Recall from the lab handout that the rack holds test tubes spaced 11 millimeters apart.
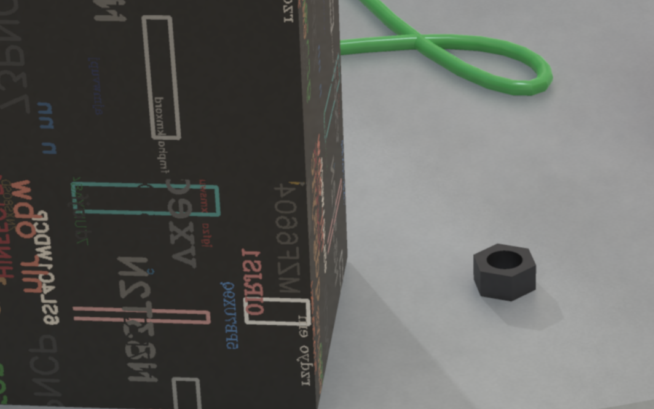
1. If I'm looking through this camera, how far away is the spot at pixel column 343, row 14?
Around 645 millimeters.
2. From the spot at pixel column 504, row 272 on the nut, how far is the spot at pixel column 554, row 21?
Roughly 146 millimeters.
